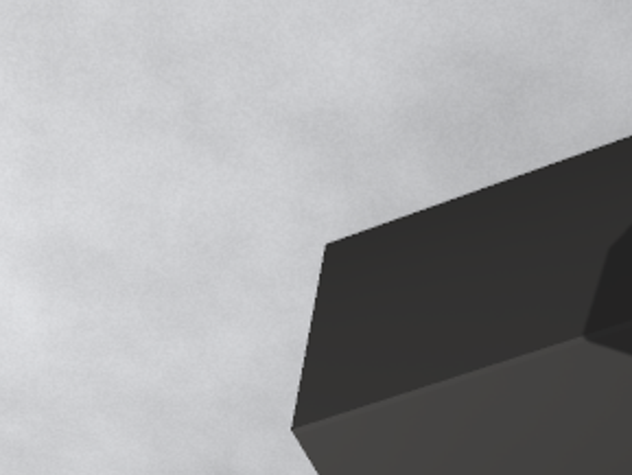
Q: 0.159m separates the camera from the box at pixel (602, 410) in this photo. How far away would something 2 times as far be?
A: 0.318m
